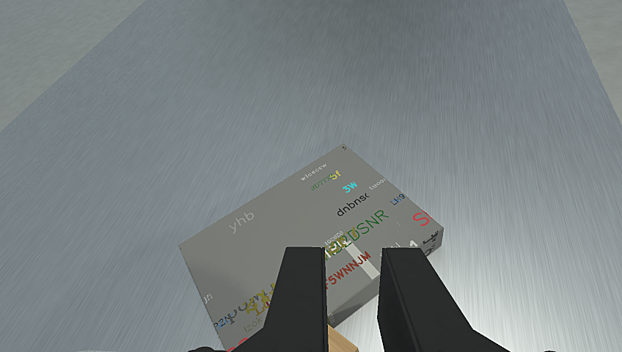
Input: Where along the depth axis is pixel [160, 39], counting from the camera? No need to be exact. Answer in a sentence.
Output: I'd say 22 inches.
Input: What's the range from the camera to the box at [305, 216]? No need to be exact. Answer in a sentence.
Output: It's about 10 inches away.
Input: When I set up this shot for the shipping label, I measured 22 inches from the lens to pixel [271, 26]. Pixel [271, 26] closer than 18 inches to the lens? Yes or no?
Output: No.
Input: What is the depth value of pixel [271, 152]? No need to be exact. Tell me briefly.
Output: 14 inches from the camera.
